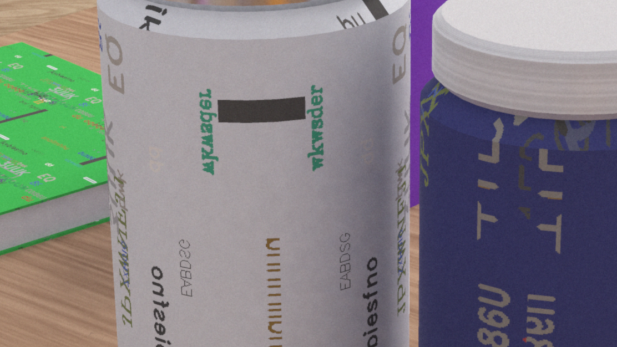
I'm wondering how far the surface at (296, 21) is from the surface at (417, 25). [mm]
204
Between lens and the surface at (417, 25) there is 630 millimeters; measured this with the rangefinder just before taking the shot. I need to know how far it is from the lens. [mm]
630
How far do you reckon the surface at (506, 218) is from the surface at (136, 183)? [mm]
101
